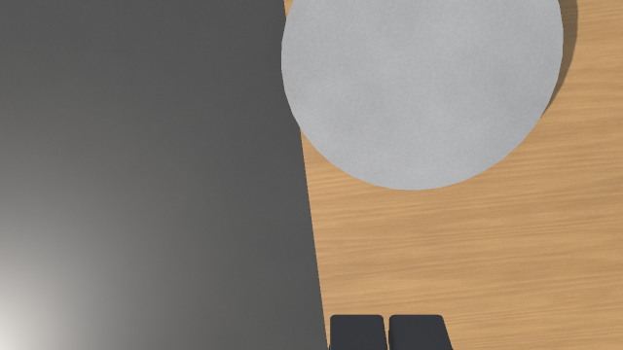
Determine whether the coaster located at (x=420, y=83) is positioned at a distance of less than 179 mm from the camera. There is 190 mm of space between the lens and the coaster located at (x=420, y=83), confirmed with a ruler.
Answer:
no
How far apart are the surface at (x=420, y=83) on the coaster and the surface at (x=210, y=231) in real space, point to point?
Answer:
about 97 mm
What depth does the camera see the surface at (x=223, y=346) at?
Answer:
about 237 mm
